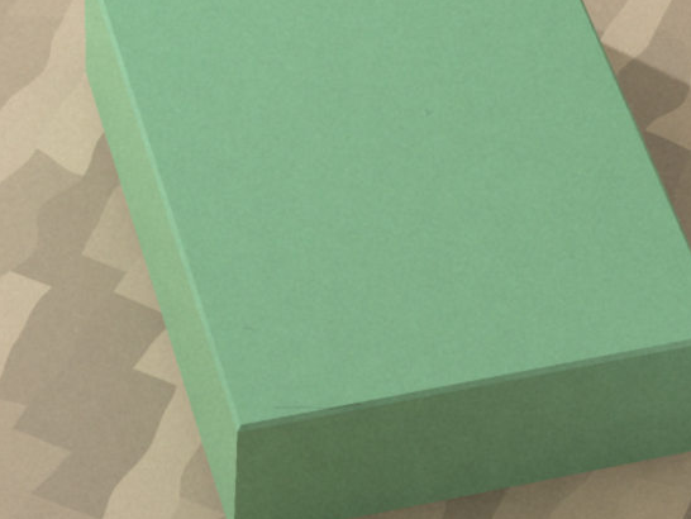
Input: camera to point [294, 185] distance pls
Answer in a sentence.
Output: It's roughly 0.63 meters from the lens.
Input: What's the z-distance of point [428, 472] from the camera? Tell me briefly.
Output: 0.62 meters or so.
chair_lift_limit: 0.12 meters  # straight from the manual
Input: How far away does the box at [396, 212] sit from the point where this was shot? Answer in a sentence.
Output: The box at [396, 212] sits about 0.63 meters away.
